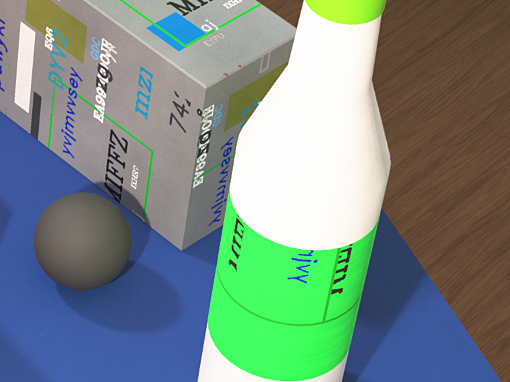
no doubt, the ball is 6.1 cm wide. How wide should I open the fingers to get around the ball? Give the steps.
Real size ≈ 6.1 cm (given)
So the width is 6.1 cm.
